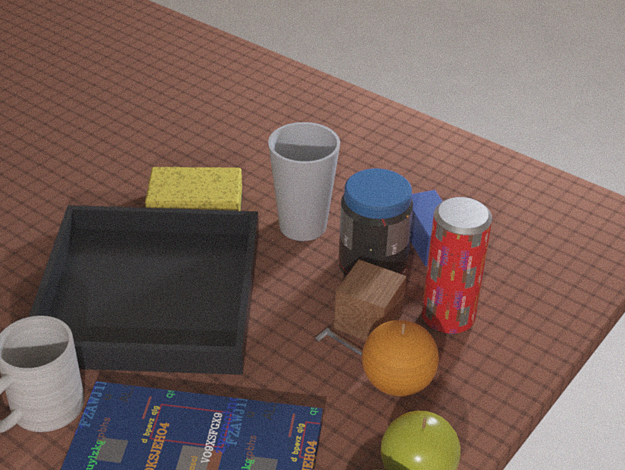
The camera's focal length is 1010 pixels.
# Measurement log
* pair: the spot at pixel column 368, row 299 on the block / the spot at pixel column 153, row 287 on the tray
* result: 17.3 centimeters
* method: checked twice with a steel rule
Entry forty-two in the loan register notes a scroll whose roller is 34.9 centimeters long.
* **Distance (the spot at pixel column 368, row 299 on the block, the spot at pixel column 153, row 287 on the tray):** 17.3 centimeters
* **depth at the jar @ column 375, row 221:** 74.3 centimeters
